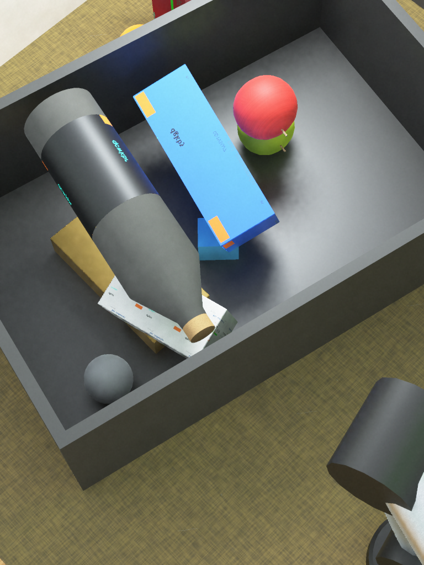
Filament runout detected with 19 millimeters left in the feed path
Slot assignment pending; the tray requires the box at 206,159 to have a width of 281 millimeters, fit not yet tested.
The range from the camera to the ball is 1191 millimeters.
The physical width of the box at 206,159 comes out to 71 millimeters.
